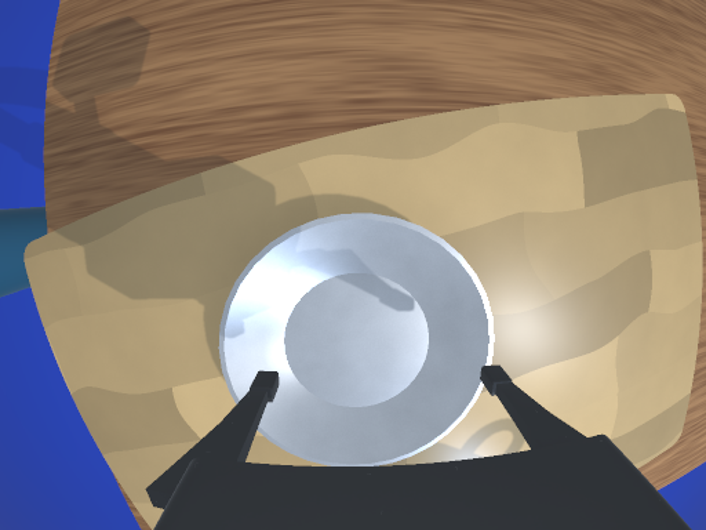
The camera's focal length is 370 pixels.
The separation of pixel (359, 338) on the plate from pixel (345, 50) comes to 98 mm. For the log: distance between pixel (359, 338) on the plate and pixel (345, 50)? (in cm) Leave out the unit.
9.8

